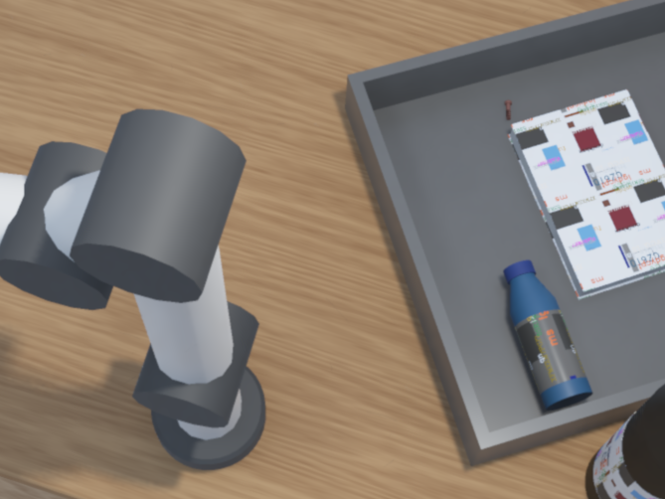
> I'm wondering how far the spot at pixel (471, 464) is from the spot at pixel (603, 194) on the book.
My estimate is 31 centimetres.
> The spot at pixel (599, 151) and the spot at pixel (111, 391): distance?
About 55 centimetres.
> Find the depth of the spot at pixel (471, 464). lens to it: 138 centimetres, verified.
No need to estimate: it's 138 centimetres.
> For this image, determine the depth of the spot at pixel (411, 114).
The camera is 153 centimetres from the spot at pixel (411, 114).
